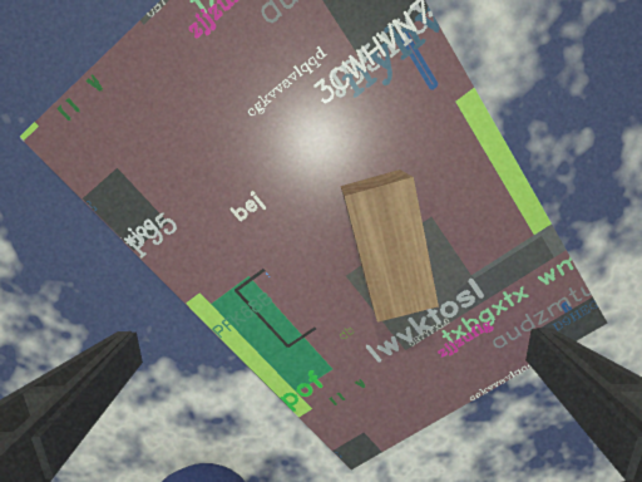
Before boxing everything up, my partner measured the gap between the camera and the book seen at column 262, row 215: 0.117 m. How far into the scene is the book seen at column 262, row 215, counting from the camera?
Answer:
0.117 m.
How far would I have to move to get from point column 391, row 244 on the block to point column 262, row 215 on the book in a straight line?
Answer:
0.043 m.
